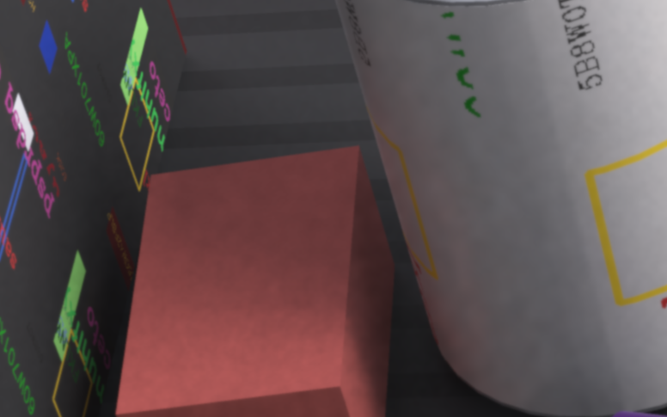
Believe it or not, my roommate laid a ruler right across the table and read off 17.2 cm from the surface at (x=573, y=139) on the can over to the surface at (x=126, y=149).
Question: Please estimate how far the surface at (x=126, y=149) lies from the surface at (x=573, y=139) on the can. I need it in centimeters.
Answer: 17.2

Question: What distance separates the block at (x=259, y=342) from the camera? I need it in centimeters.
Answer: 75.6

